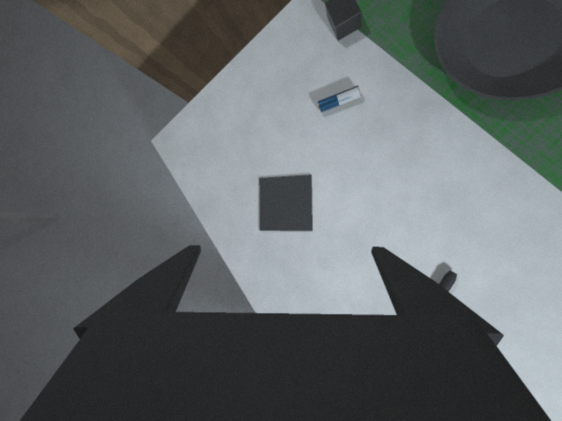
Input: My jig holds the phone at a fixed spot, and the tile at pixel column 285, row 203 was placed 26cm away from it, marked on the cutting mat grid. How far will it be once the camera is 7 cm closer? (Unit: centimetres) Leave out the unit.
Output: 19
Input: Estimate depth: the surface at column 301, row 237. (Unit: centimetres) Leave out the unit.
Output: 25.6
